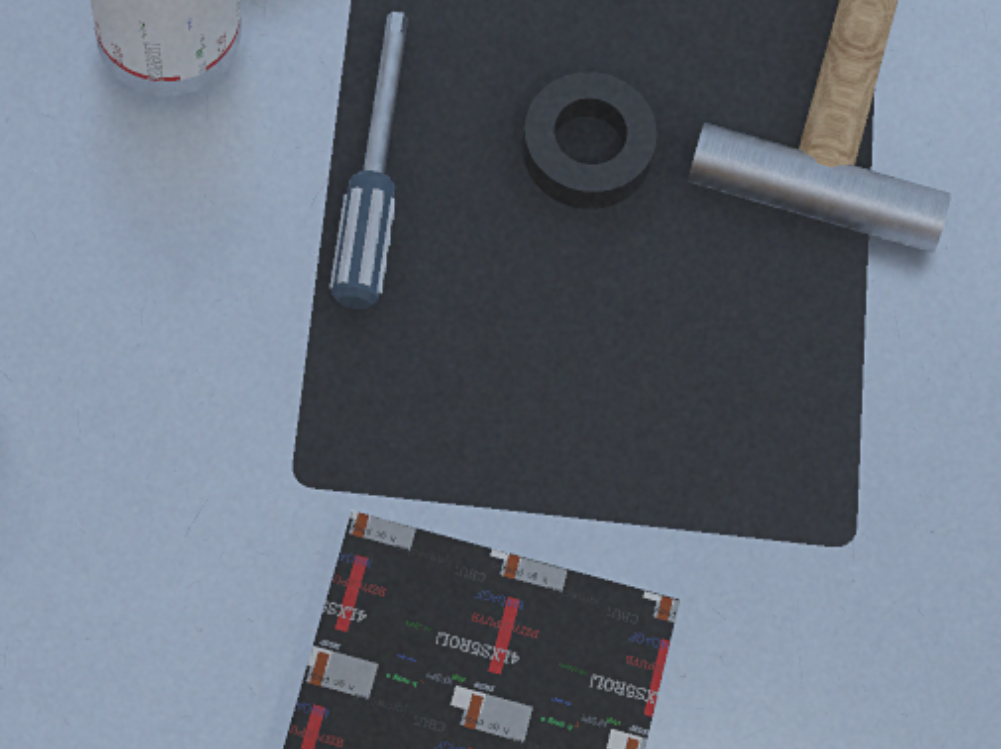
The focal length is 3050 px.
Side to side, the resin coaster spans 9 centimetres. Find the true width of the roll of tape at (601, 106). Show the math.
Distance from the camera: about 133.0 cm
Endpoints: (524, 129), (653, 151)
Size in pixels = sqrt((653 - 524)^2 + (151 - 129)^2) = 131 px
Real size = distance from the camera * size in pixels / focal length = 133.0 * 131 / 3050 = 5.7 cm
